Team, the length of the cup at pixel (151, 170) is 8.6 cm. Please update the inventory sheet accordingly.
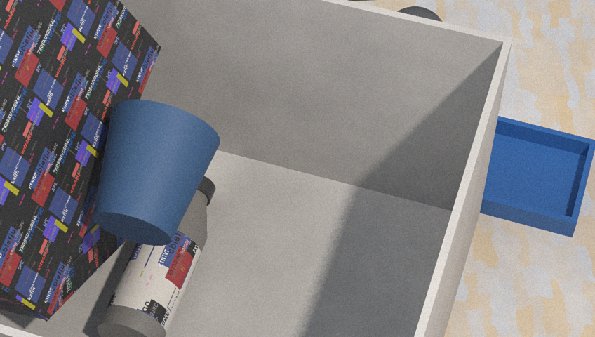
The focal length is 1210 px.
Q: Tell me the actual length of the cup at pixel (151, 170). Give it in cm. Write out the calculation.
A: Actual span ≈ 8.6 cm (as stated)
So the length is 8.6 cm.
